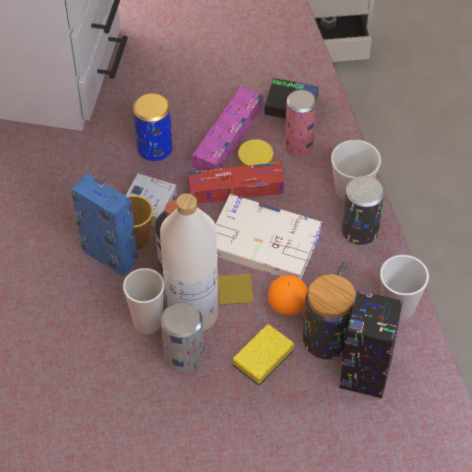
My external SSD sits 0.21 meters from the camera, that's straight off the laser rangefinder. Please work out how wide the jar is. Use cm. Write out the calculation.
Depth ~ 204.3 cm
Edges: (305, 311), (348, 321)
Span in pixels = sqrt((348 - 305)**2 + (321 - 311)**2) = 44 px
Focal length ~ 1290 px
Actual span = depth * span in pixels / focal length = 204.3 * 44 / 1290 = 7.0 cm
